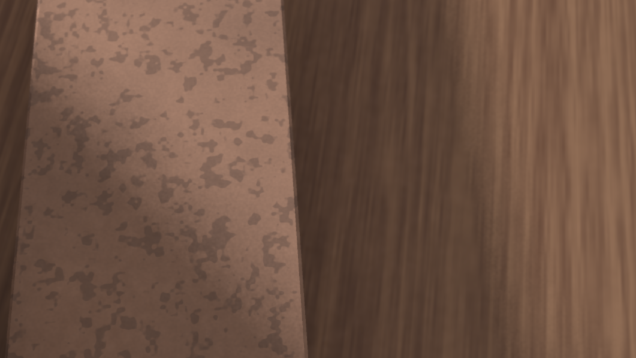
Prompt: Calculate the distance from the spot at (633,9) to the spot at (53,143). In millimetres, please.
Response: approx. 182 mm

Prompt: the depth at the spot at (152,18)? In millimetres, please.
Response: approx. 281 mm

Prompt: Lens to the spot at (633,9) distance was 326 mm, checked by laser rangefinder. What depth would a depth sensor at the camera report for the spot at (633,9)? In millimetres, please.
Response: 326 mm

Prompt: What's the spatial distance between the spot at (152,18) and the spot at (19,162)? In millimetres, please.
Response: approx. 56 mm

